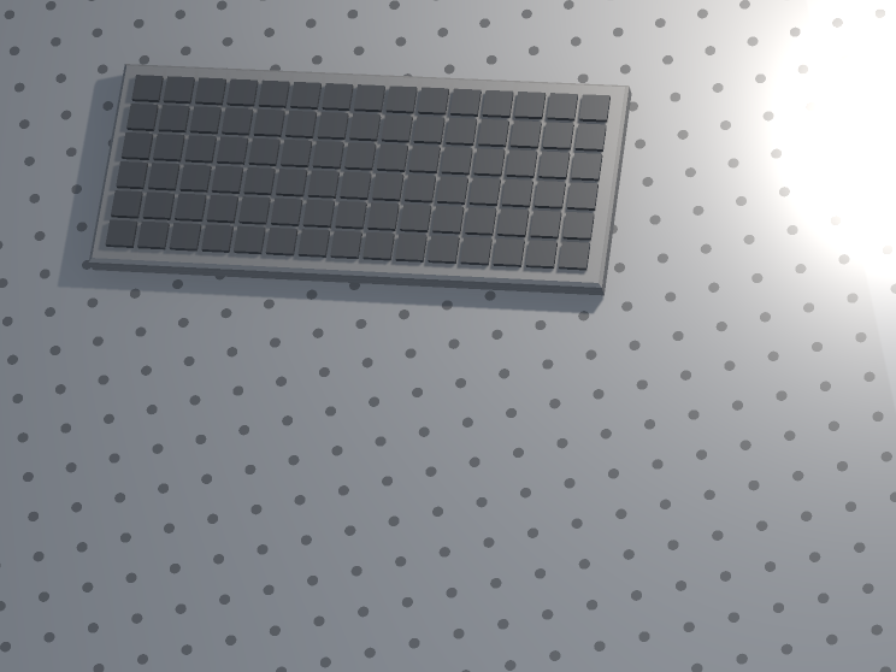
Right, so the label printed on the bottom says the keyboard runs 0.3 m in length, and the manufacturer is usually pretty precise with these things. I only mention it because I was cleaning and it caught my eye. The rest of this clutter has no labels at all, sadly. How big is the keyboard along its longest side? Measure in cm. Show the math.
Actual span = 30.0 cm (as stated)
Answer: 30.0 cm
